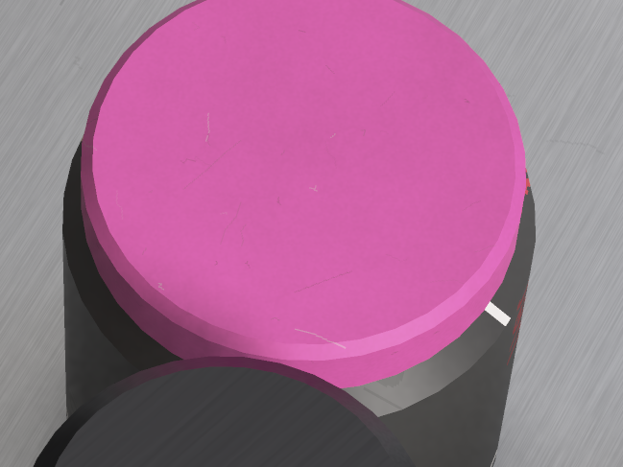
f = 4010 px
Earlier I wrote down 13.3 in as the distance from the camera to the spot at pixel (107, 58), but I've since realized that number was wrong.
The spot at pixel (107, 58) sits 31.8 in from the camera.
